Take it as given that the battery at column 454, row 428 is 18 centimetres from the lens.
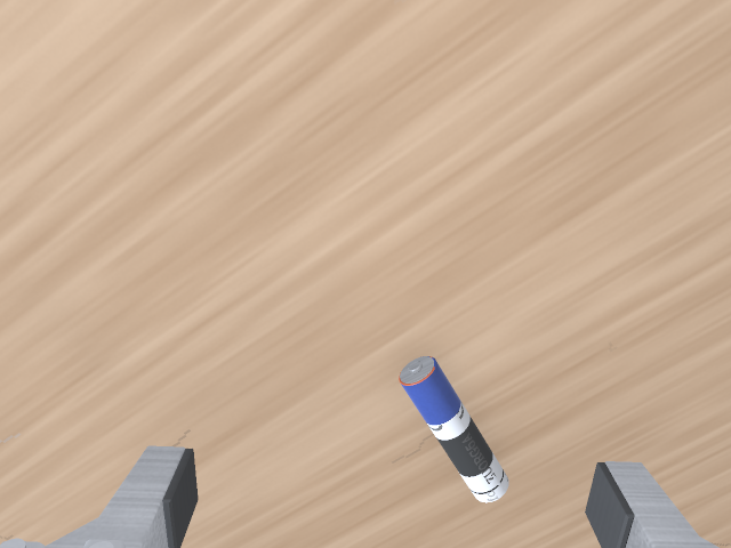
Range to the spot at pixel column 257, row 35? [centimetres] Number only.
15
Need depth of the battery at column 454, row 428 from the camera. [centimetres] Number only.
18
